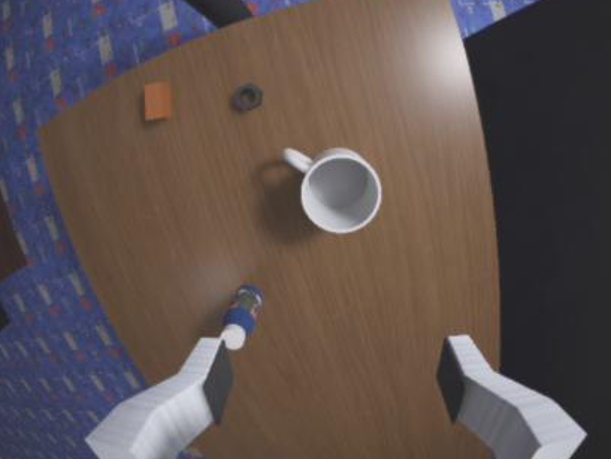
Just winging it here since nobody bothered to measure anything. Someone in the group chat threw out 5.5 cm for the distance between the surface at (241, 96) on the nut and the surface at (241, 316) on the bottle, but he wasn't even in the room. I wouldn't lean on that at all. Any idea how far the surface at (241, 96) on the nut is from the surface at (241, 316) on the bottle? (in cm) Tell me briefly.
Looks like 28.6 cm.
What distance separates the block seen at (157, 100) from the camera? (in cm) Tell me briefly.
Roughly 40.2 cm from the viewpoint.
